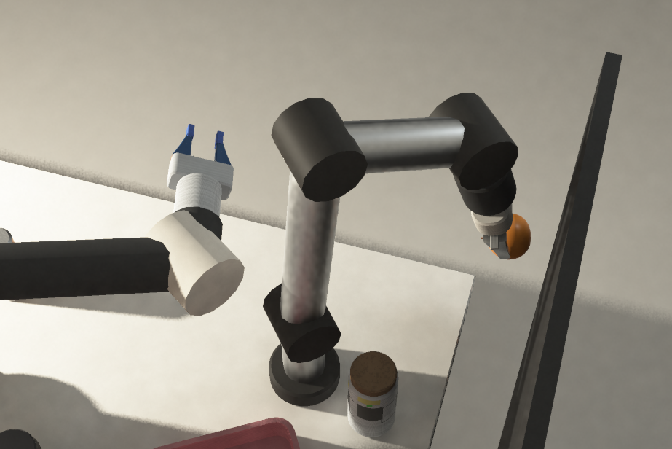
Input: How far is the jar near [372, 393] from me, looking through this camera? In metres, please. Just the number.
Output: 1.46
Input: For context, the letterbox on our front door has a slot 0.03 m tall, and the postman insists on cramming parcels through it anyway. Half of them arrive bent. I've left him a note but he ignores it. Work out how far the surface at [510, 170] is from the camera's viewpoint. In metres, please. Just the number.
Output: 1.38
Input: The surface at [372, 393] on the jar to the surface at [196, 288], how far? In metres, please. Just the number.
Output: 0.28
